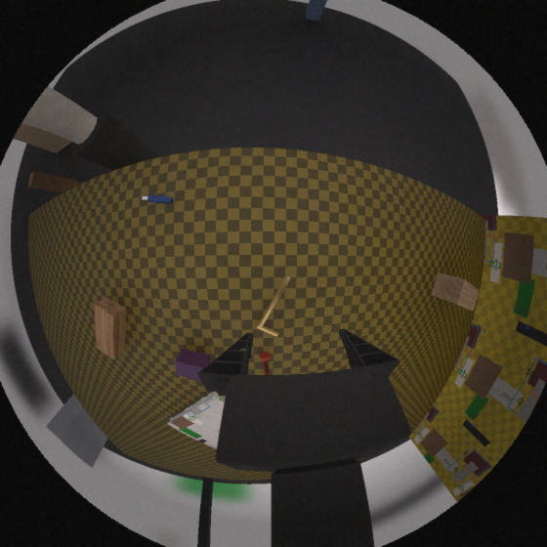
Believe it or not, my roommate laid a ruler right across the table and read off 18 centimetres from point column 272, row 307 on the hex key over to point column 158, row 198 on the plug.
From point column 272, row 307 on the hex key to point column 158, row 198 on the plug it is 18 centimetres.
